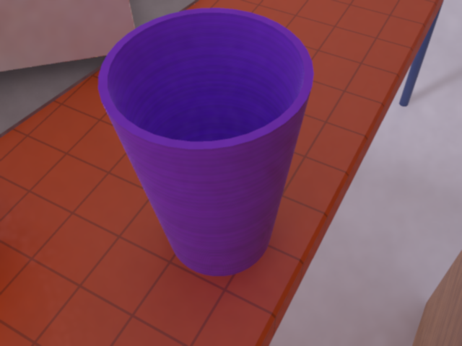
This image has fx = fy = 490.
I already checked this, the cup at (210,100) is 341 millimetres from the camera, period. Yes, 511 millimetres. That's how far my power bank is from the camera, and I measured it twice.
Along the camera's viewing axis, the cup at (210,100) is 341 millimetres out.
